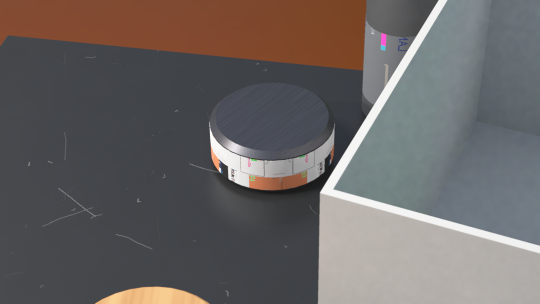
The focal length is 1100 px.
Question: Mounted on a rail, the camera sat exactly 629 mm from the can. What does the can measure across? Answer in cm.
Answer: 7.2cm wide.

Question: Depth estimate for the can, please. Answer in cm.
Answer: 62.9cm from the camera.

